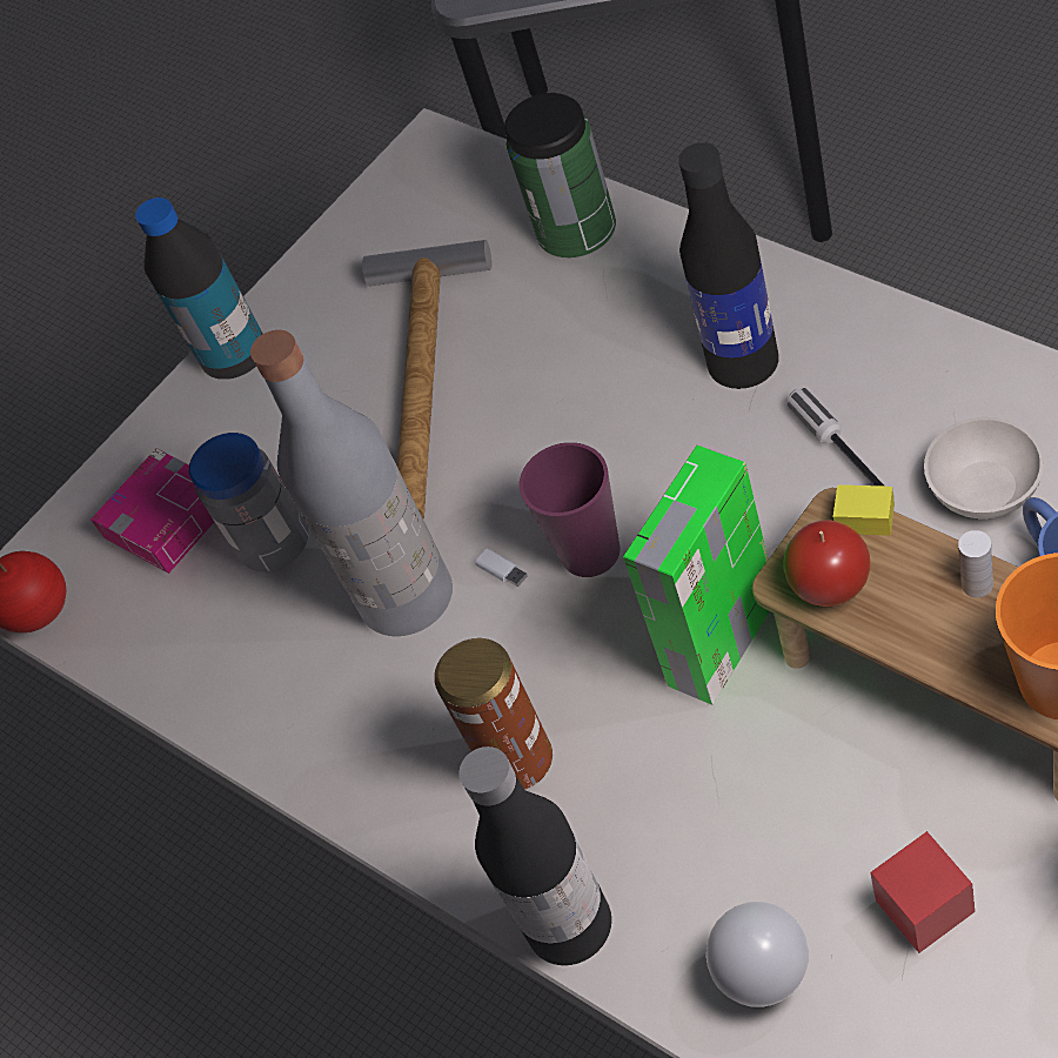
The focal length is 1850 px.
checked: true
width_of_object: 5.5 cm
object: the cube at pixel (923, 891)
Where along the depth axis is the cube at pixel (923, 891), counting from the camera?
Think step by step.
True span ≈ 5.5 cm (given)
Endpoints: (889, 916), (956, 867)
Span in pixels = sqrt((956 - 889)^2 + (916 - 867)^2) = 83 px
Depth = focal length * true span / span in pixels = 1850 * 5.5 / 83 = 122.6 cm
